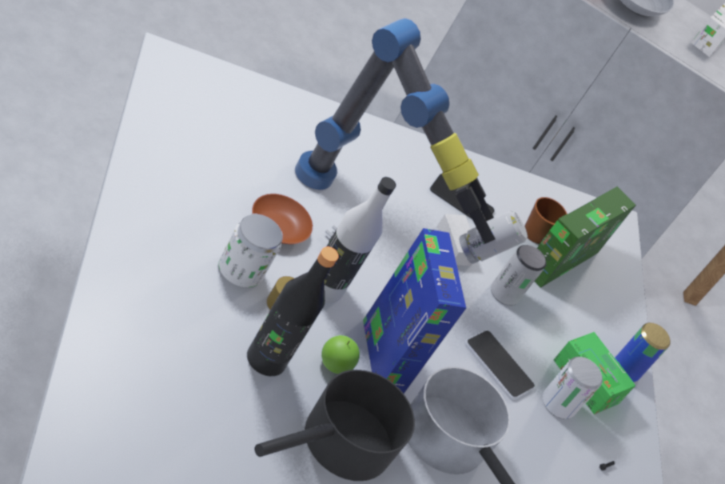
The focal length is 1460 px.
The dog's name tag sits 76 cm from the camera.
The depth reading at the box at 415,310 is 254 cm.
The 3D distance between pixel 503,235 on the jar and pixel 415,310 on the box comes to 26 cm.
